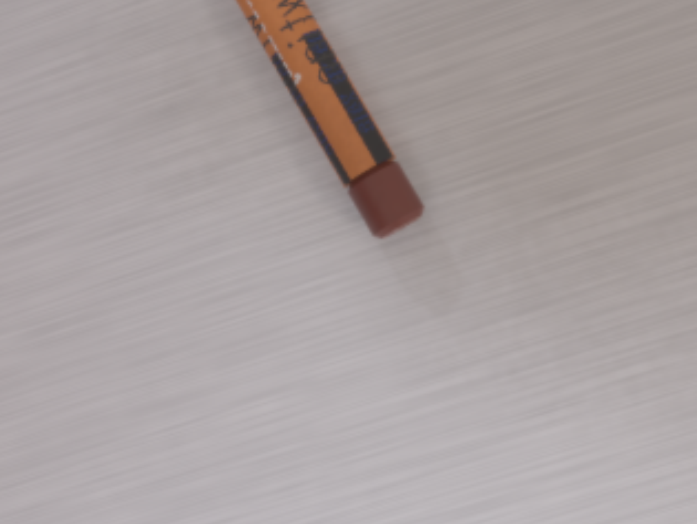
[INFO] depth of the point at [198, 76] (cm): 21
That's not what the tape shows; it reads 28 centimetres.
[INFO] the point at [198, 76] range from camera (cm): 28
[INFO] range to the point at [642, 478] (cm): 27
